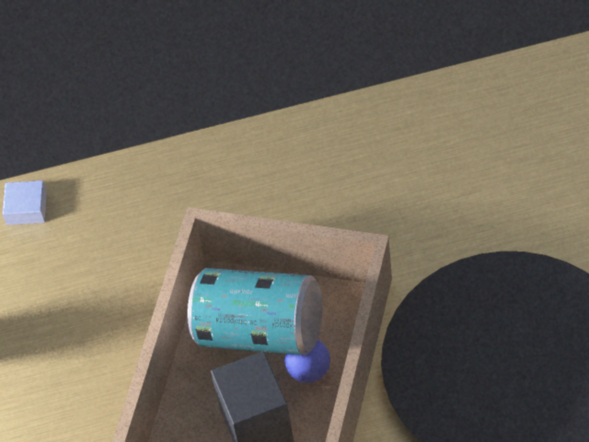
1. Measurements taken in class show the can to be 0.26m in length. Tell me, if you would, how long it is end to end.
0.26m
